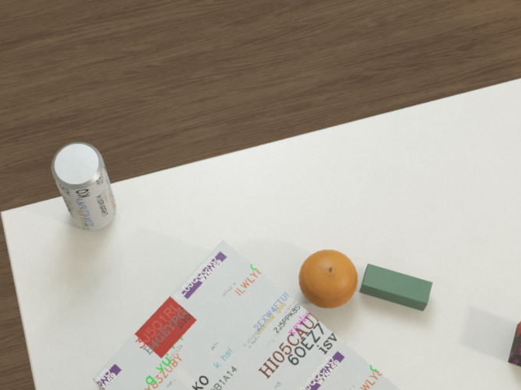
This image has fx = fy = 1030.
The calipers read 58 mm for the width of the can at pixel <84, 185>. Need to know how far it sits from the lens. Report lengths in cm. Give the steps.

Physical size = 5.8 cm (as stated)
Opposite edges: (62, 196), (107, 176)
Size in the image = sqrt((107 - 62)**2 + (196 - 176)**2) = 49 px
Depth = focal length * physical size / size in the image = 1030 * 5.8 / 49 = 121.9 cm
